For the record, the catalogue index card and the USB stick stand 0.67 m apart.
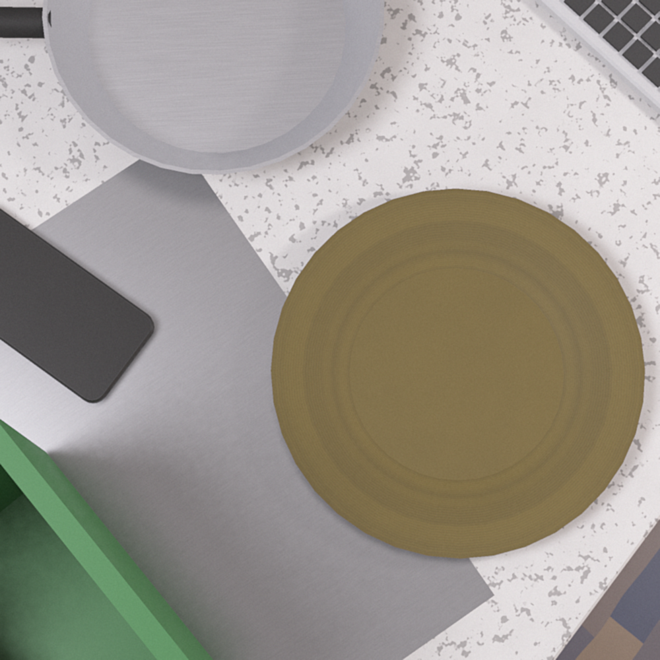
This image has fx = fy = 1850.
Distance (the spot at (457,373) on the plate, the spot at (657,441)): 0.15 m
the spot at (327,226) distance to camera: 1.32 m
